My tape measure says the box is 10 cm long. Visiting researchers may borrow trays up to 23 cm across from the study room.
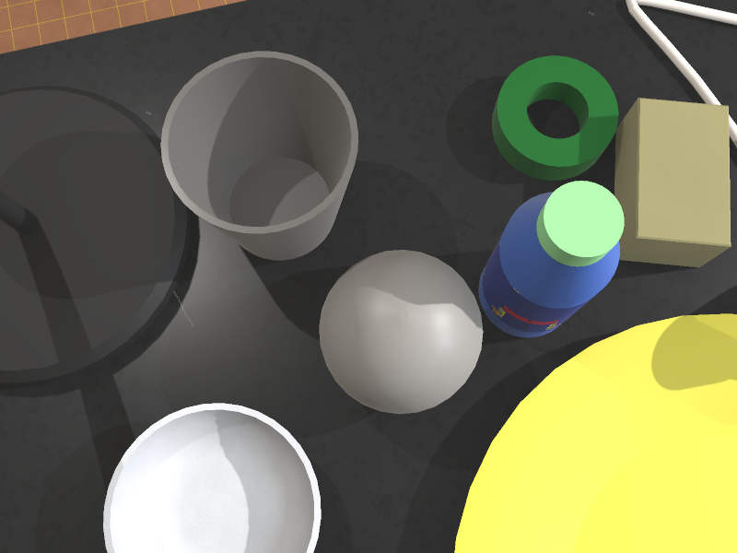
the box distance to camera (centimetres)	47
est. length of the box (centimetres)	10
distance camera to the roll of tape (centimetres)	52
